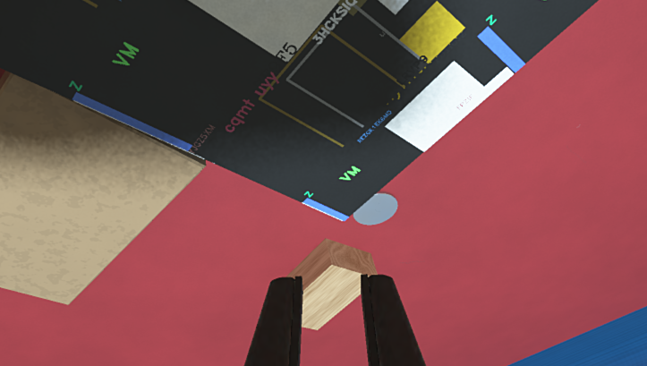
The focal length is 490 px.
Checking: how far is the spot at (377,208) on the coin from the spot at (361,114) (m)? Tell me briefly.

Just about 0.097m.

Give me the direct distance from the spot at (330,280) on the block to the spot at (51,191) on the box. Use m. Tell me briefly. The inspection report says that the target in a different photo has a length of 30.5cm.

approx 0.144m

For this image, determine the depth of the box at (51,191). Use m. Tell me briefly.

It's roughly 0.173m from the lens.

